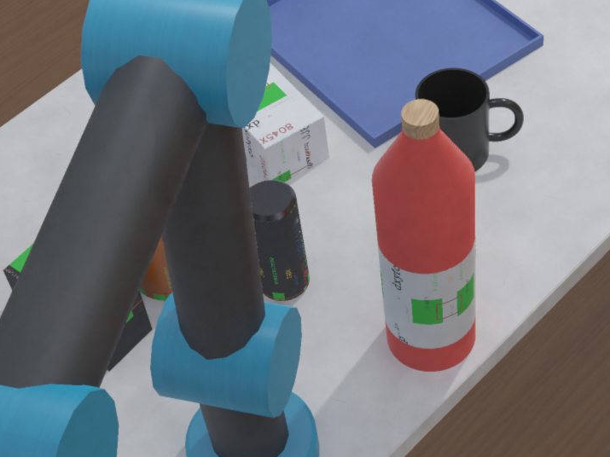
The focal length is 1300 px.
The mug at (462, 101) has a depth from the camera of 1425 millimeters.
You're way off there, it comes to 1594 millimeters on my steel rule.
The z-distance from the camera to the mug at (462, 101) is 1594 millimeters.
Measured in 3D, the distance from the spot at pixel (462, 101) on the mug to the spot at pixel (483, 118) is 75 millimeters.
